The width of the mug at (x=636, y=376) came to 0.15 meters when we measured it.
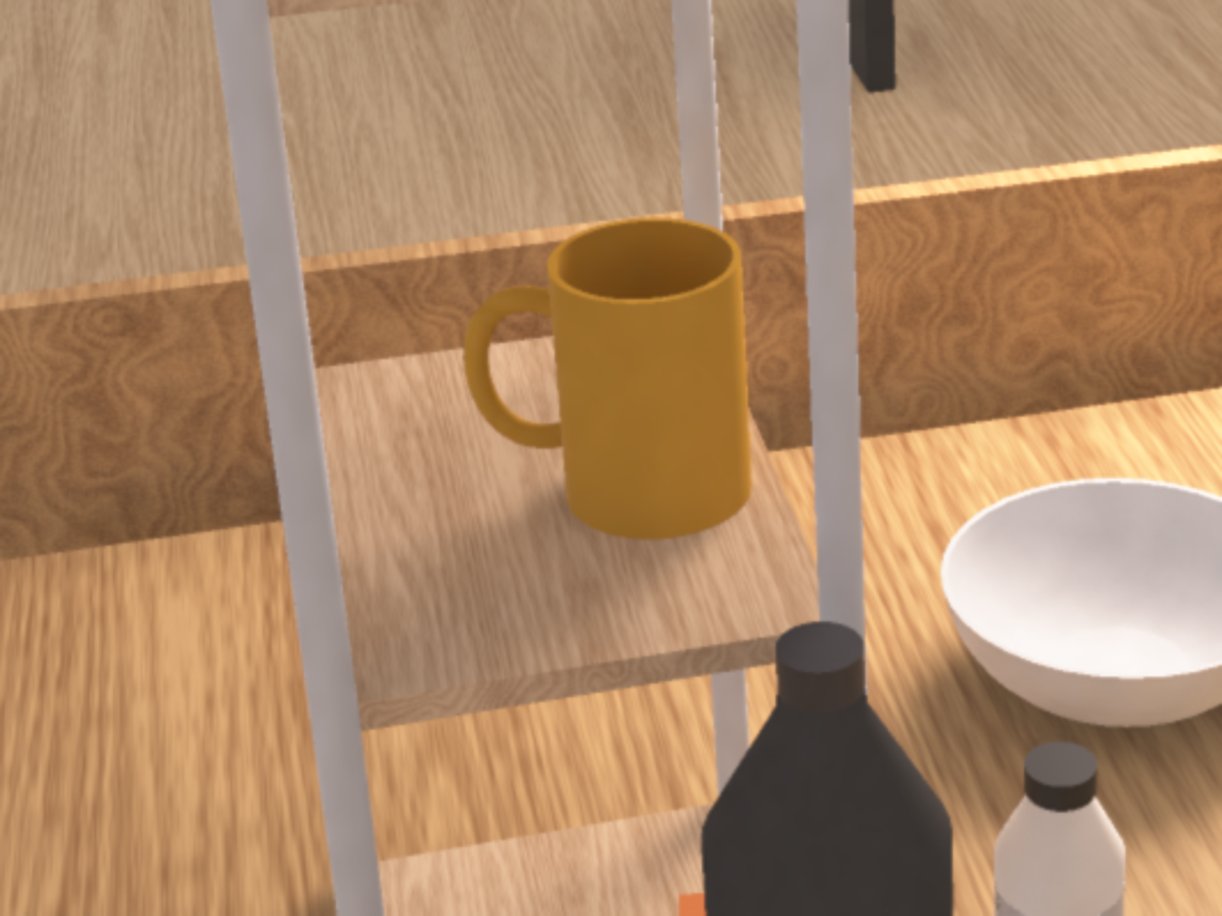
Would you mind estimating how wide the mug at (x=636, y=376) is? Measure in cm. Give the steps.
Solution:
True size = 15.0 cm (your figure)
Answer: 15.0 cm
